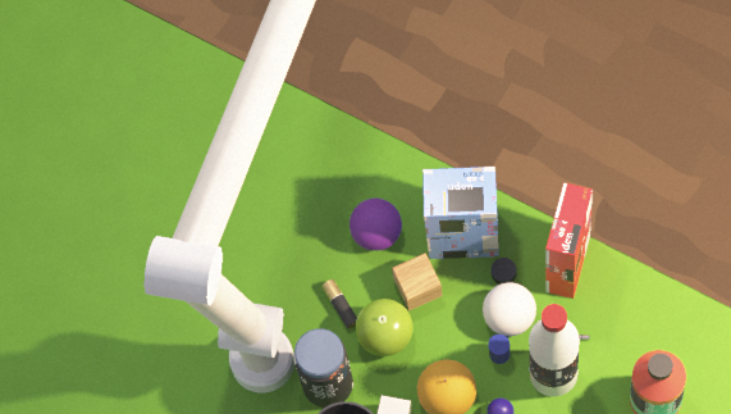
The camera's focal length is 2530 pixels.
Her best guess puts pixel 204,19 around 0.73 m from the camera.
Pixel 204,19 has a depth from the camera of 4.1 m.
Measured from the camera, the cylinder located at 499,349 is 3.13 m away.
